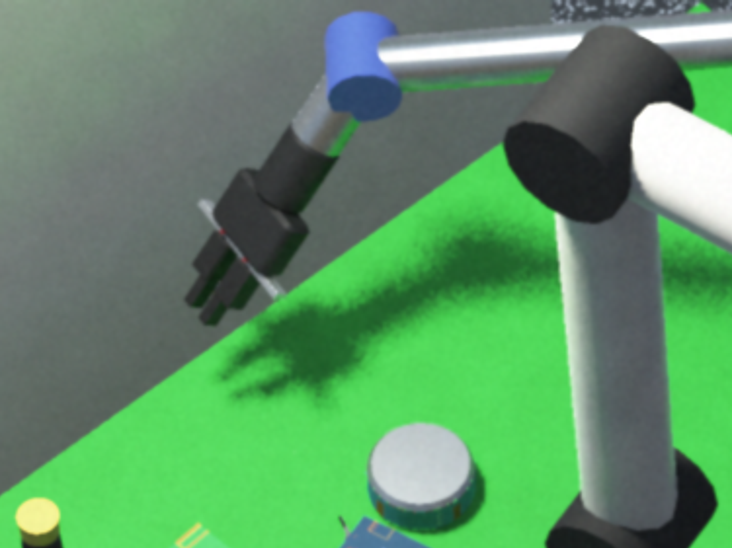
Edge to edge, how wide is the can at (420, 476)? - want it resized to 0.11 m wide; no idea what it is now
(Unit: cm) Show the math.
Depth ≈ 387.2 cm
Edges: (367, 476), (473, 476)
Span in the image = 473 - 367 = 106 px
Focal length ≈ 4970 px
Physical span = depth * span in the image / focal length = 387.2 * 106 / 4970 = 8.3 cm
